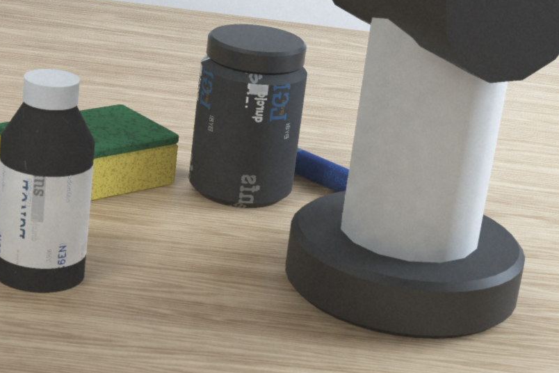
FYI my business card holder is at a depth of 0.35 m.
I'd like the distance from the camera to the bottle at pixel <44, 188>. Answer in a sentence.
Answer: Its depth is about 0.806 m.
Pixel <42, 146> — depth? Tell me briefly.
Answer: About 0.8 m from the camera.
